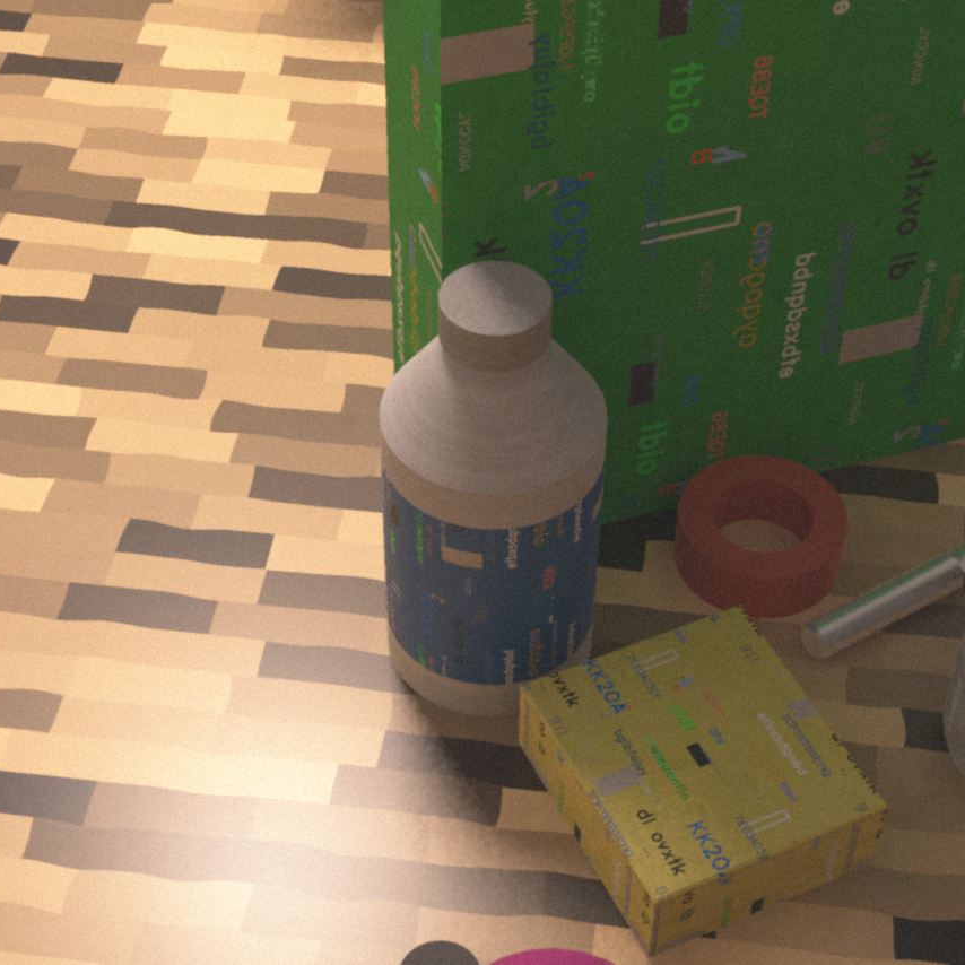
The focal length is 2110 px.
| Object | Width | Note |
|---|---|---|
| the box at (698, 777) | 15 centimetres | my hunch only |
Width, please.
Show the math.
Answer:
Distance ≈ 59.6 cm
Endpoints: (580, 844), (813, 704)
Span in pixels = sqrt((813 - 580)^2 + (844 - 704)^2) = 272 px
Physical span = distance * span in pixels / focal length = 59.6 * 272 / 2110 = 7.7 cm
